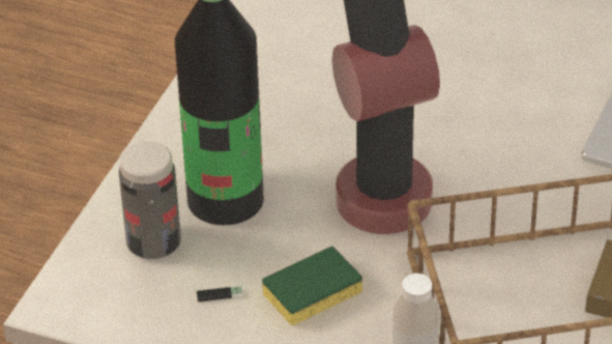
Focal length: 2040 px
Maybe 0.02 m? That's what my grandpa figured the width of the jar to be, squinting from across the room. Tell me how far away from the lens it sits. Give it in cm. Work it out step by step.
Real span ≈ 6.0 cm
Edges: (121, 202), (177, 197)
Span in pixels = √((177 − 121)² + (202 − 197)²) = 56 px
Distance from the camera = focal length × real span ÷ span in pixels = 2040 × 6.0 ÷ 56 = 218.6 cm
